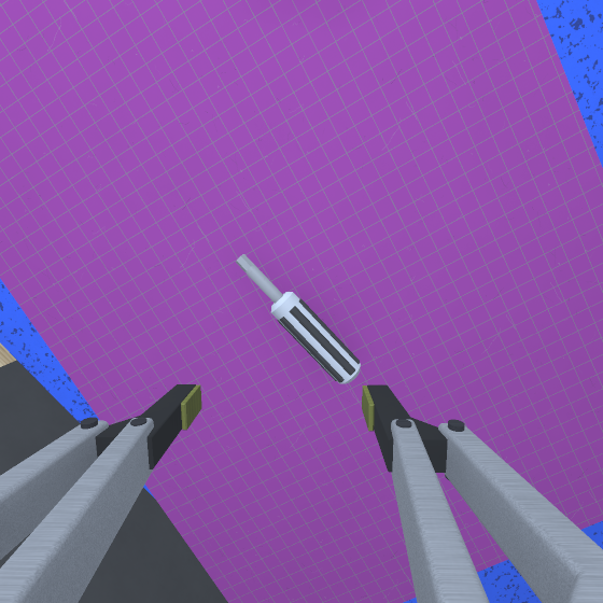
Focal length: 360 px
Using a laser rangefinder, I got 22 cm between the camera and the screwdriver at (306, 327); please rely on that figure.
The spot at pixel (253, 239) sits 23 cm from the camera.
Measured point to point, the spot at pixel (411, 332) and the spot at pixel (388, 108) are 14 cm apart.
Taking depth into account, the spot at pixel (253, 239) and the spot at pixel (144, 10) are 14 cm apart.
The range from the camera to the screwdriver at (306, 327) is 22 cm.
